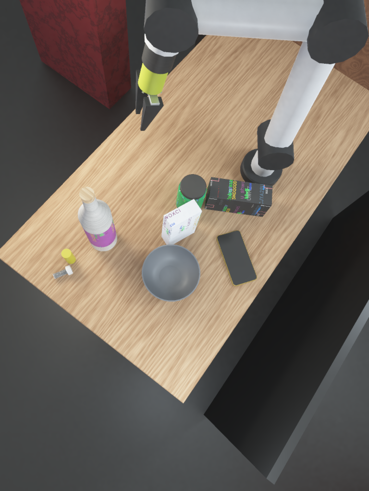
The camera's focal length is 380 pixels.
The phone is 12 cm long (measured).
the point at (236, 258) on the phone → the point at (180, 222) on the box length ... 19 cm
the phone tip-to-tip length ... 12 cm
